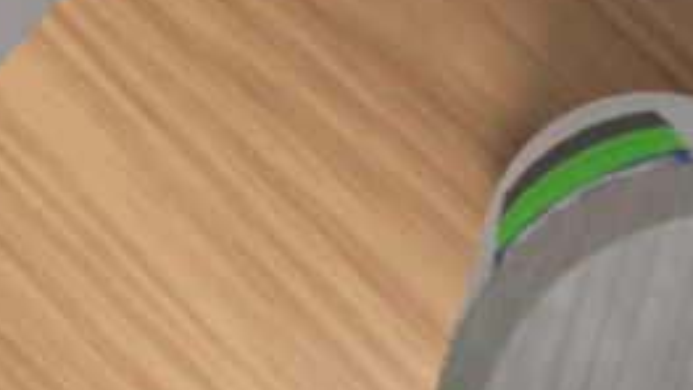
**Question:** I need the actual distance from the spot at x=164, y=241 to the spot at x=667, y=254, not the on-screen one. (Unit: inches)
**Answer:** 6.1

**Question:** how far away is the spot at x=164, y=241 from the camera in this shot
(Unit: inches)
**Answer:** 11.1

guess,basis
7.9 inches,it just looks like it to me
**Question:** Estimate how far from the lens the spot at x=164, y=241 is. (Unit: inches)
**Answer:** 11.1

